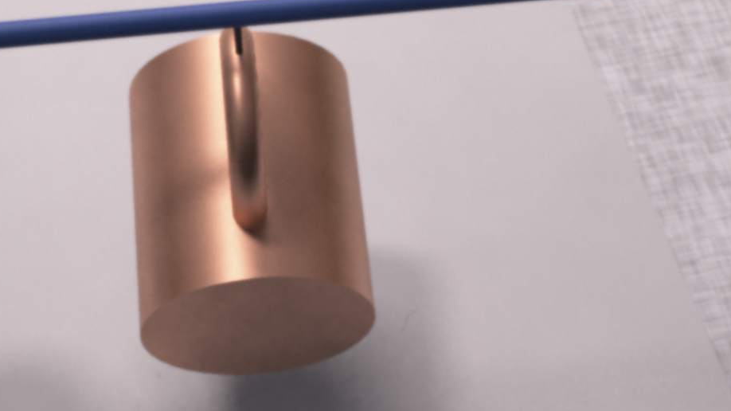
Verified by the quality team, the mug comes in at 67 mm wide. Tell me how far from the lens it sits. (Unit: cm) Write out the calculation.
Real size ≈ 6.7 cm (your figure)
Edges: (134, 212), (359, 189)
Size in the image = √((359 − 134)² + (212 − 189)²) = 226 px
Focal length ≈ 1870 px
Depth = focal length × real size ÷ size in the image = 1870 × 6.7 ÷ 226 = 55.4 cm
